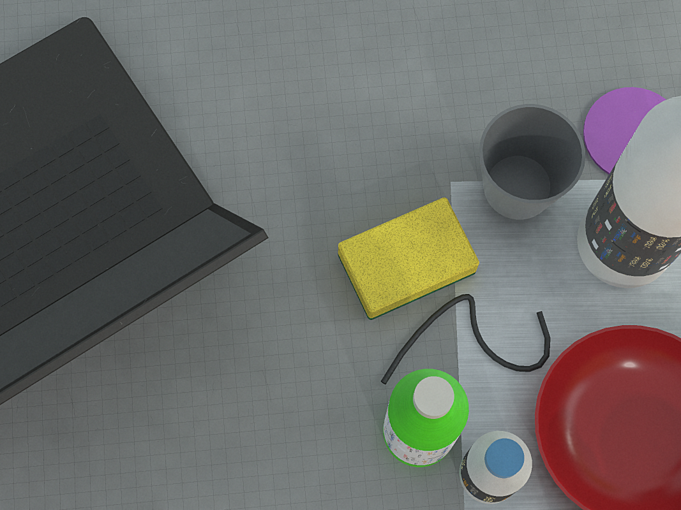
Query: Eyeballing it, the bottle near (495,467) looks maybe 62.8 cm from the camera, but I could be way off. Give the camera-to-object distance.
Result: In camera coordinates, the bottle near (495,467) has a depth of 99.9 cm.
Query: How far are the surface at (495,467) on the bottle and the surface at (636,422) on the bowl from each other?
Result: Straight-line distance, the surface at (495,467) on the bottle to the surface at (636,422) on the bowl: 18.1 cm.
